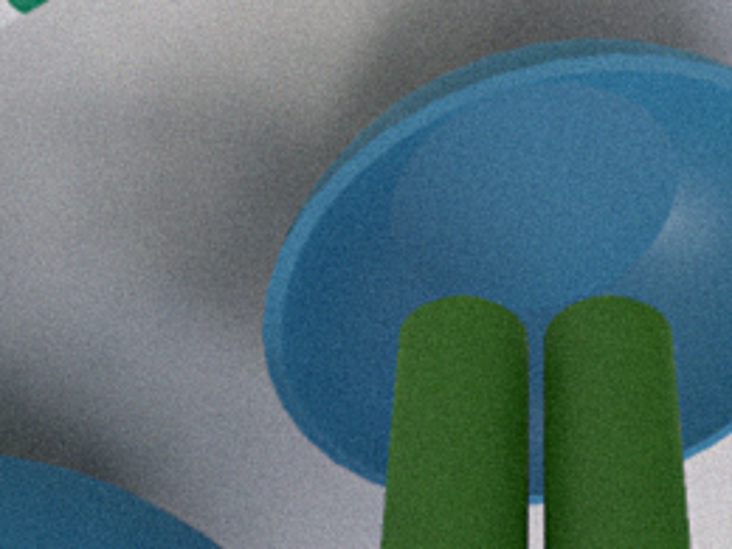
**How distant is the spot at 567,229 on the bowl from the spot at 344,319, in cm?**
4.7 cm

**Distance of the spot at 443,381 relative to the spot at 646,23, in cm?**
18.2 cm

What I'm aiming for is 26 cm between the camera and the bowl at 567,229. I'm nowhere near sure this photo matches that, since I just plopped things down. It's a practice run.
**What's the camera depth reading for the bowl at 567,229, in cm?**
28.1 cm

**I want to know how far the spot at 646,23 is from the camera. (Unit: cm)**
25.4 cm

